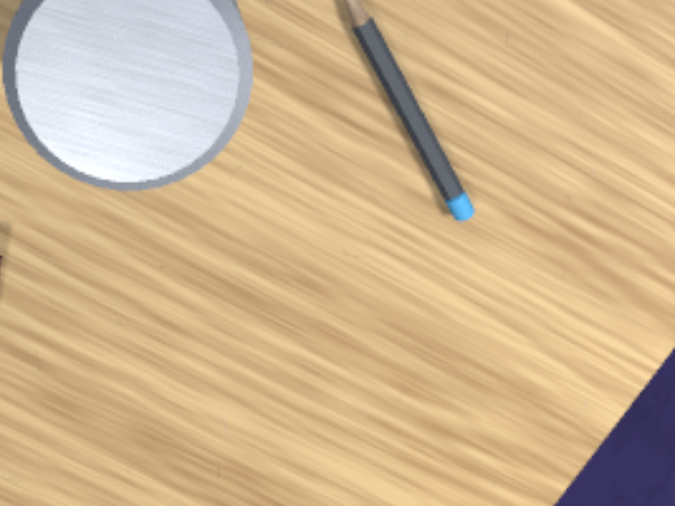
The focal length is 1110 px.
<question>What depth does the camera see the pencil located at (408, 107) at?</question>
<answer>Approximately 0.416 m.</answer>
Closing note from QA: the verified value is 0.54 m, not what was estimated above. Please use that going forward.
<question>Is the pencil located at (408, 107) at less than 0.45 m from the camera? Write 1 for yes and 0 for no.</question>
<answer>0</answer>
